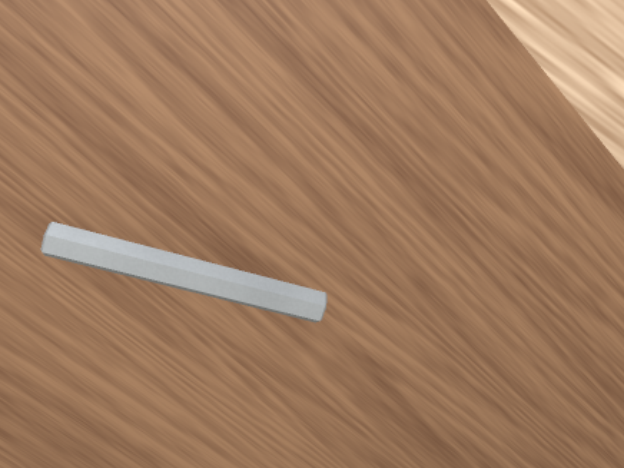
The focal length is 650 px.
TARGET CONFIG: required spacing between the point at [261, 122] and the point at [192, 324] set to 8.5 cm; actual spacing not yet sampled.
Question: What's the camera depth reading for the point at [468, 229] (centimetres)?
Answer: 18.4 centimetres

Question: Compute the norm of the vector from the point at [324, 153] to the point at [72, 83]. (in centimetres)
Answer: 6.4 centimetres

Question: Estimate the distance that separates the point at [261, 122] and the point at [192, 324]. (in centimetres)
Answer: 5.9 centimetres

